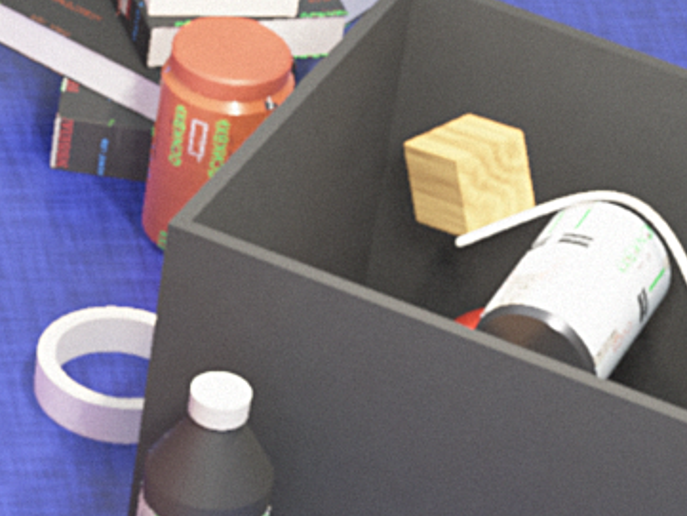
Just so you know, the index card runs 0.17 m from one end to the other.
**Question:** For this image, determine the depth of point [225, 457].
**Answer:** Point [225, 457] sits about 2.76 m away.

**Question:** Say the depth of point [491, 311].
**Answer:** Point [491, 311] sits about 2.9 m away.

